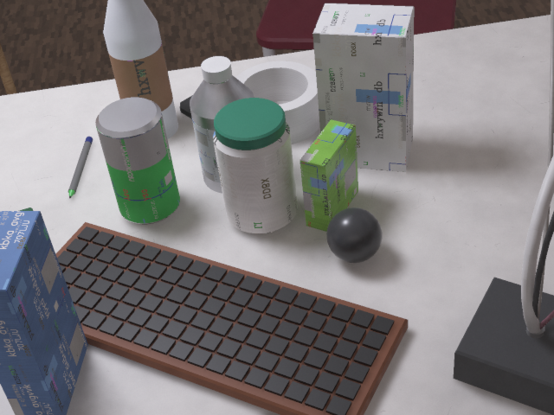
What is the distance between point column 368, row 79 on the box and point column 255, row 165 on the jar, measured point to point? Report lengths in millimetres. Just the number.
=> 151
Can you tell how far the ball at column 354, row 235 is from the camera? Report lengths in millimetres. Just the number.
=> 848
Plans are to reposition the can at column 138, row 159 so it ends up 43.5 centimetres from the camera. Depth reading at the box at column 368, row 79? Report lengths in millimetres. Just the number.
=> 910
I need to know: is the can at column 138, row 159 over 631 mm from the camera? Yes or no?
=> yes
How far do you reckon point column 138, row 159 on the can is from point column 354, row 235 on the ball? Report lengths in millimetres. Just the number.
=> 226
